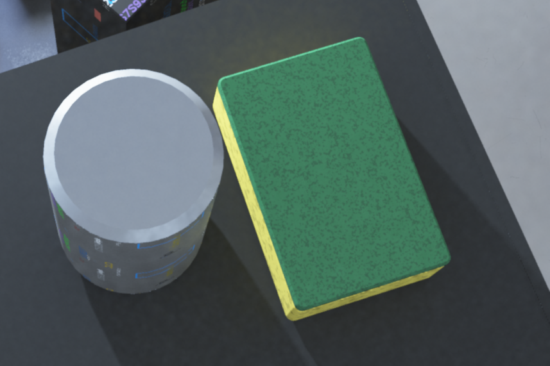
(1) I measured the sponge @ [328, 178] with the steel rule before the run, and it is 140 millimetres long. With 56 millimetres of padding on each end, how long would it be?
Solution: 252 millimetres
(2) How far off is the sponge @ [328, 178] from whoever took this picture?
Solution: 711 millimetres
